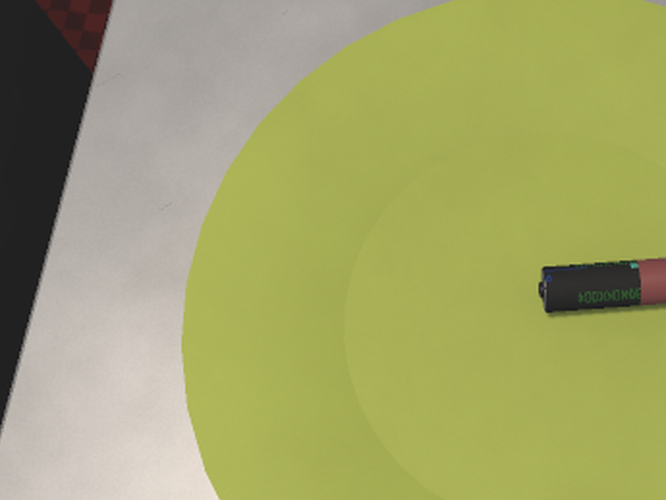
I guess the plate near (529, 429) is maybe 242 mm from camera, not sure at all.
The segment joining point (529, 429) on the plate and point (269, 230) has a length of 104 mm.
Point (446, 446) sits 281 mm from the camera.
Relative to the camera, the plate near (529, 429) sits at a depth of 279 mm.
